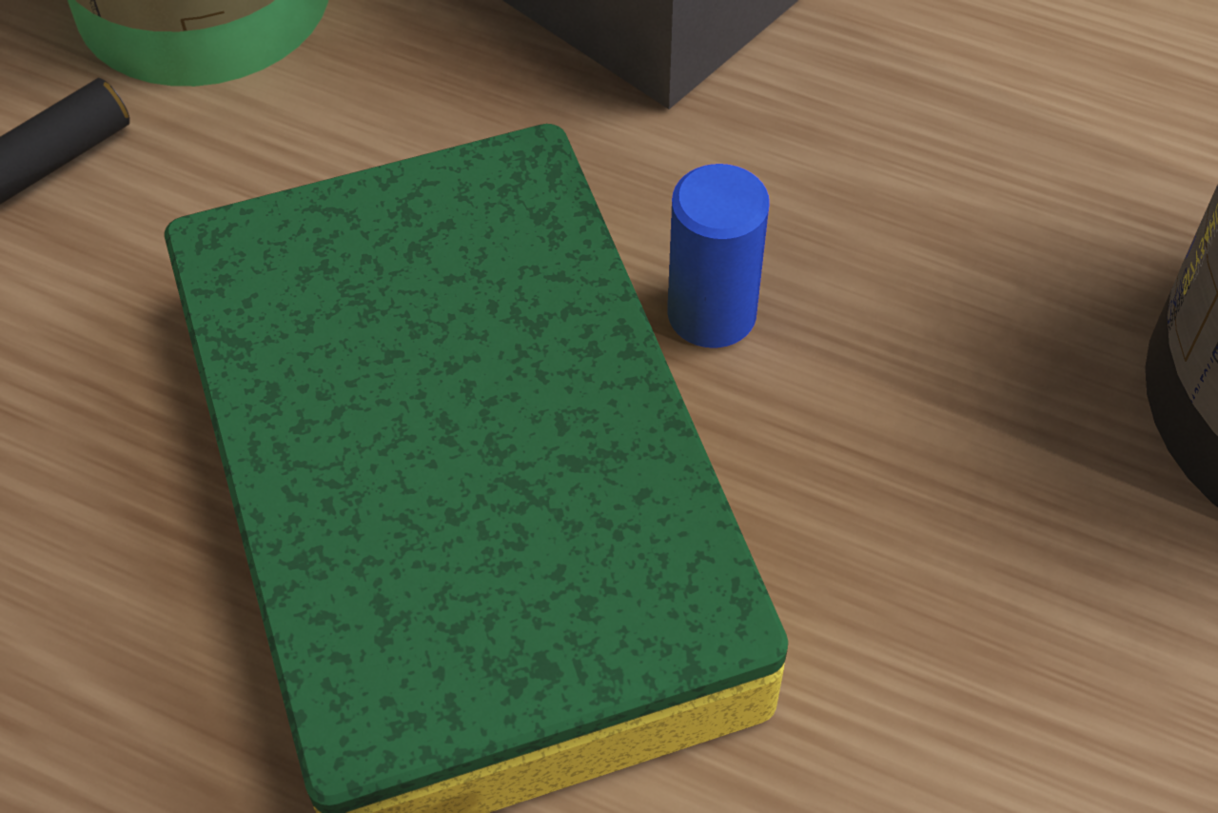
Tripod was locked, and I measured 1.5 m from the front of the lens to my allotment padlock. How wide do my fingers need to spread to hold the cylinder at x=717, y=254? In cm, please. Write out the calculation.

Depth ~ 28.8 cm
Edges: (669, 252), (763, 258)
Apparent size = sqrt((763 - 669)**2 + (258 - 252)**2) = 94 px
Focal length ~ 1710 px
Real size = depth * apparent size / focal length = 28.8 * 94 / 1710 = 1.6 cm
